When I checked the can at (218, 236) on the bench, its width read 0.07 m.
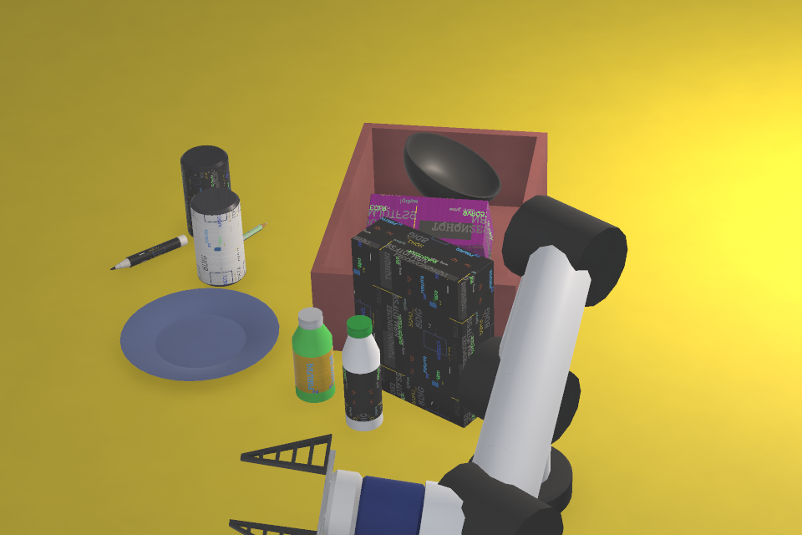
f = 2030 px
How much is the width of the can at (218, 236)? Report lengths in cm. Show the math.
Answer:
True size = 7.0 cm (given)
So the width is 7.0 cm.
